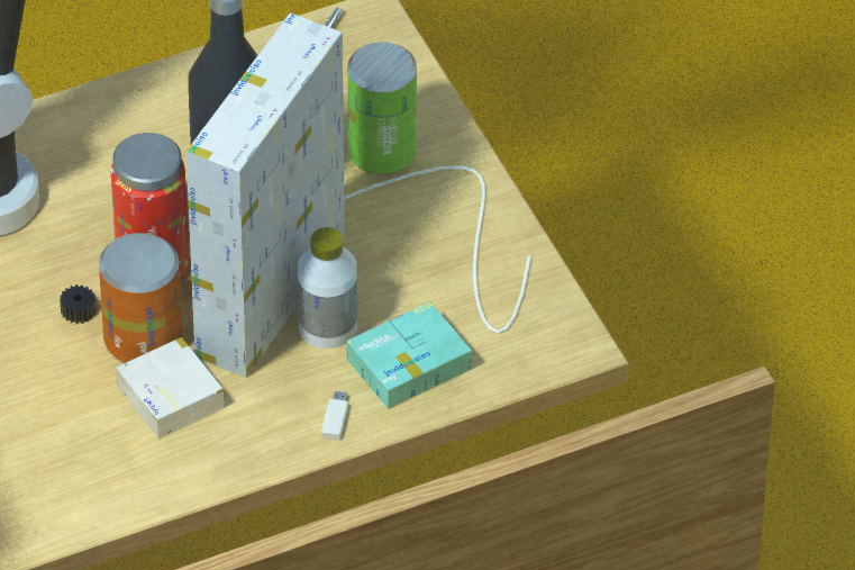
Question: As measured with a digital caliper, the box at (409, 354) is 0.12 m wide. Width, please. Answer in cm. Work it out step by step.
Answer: Actual size = 12.0 cm (given)
Answer: 12.0 cm
